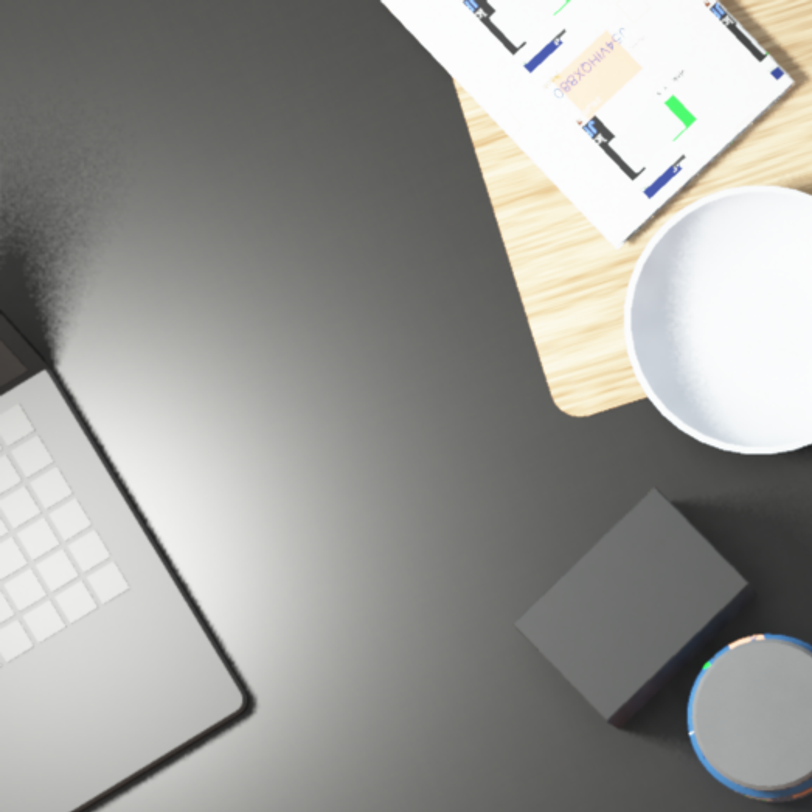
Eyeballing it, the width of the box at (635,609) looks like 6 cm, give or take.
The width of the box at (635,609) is 10 cm.
